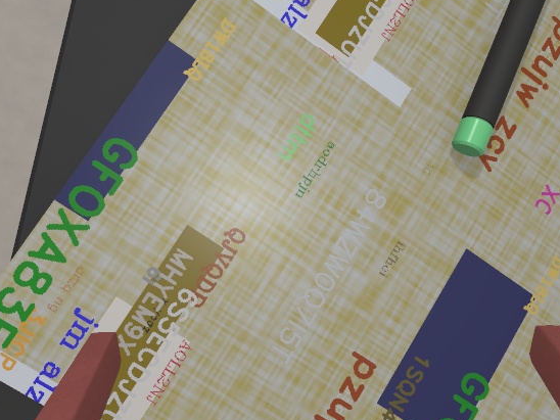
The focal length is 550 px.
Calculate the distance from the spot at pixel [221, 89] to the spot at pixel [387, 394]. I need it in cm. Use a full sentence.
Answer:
Between the spot at pixel [221, 89] and the spot at pixel [387, 394], the distance is 13.7 cm.
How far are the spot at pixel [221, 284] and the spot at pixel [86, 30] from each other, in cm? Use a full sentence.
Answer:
The spot at pixel [221, 284] and the spot at pixel [86, 30] are 10.7 cm apart.
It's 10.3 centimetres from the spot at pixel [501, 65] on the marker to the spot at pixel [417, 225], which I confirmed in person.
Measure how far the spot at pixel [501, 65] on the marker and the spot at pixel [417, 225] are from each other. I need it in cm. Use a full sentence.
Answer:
A straight line from the spot at pixel [501, 65] on the marker to the spot at pixel [417, 225] would be 10.3 cm long.
